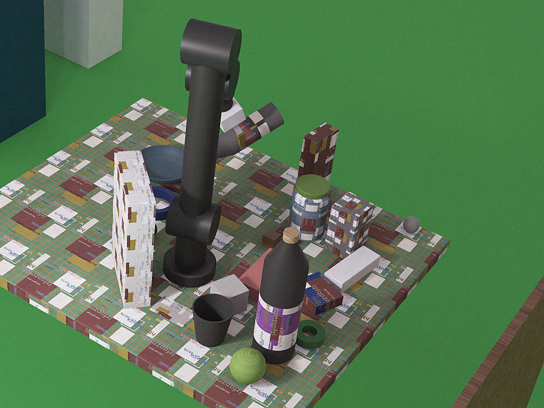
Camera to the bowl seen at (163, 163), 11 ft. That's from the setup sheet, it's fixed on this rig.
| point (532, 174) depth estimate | 17.9 ft |
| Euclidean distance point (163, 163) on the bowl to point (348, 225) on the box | 2.2 ft |
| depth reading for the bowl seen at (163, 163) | 11 ft |
